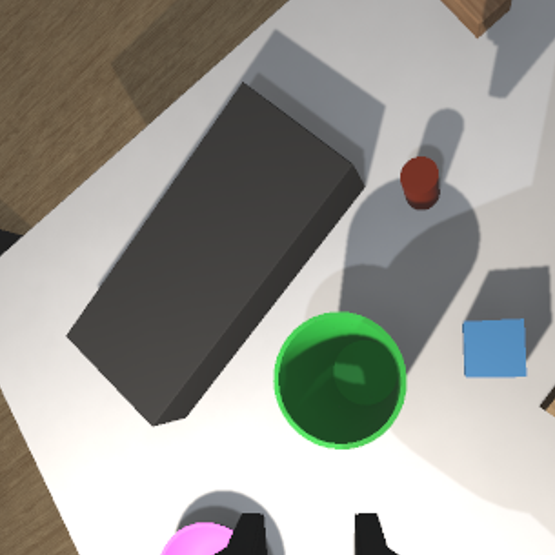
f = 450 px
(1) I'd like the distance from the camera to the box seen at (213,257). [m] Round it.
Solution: 0.32 m
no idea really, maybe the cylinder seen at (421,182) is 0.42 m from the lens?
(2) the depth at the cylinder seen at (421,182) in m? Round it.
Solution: 0.28 m
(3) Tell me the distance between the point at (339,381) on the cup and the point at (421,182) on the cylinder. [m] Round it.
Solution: 0.15 m
